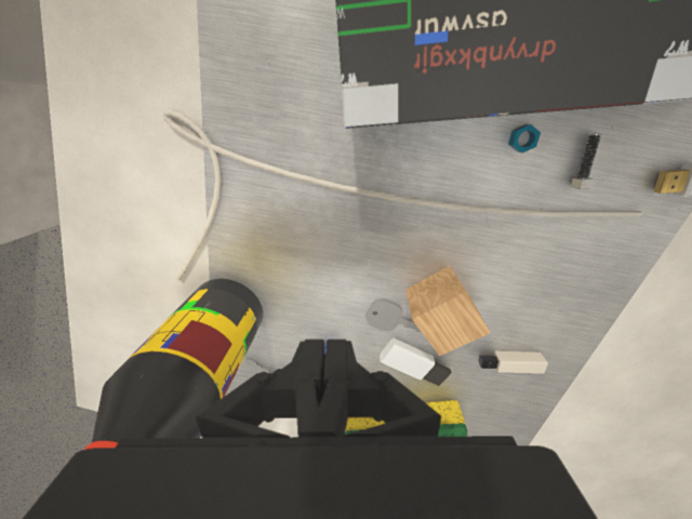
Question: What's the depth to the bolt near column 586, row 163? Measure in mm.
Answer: The camera sees the bolt near column 586, row 163 at a depth of 167 millimetres.

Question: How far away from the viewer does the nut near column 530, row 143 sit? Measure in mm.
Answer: The distance between the lens and the nut near column 530, row 143 is 166 millimetres.

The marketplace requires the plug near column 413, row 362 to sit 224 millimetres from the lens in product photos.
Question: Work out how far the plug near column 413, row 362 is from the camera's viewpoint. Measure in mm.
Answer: The distance between the lens and the plug near column 413, row 362 is 233 millimetres.

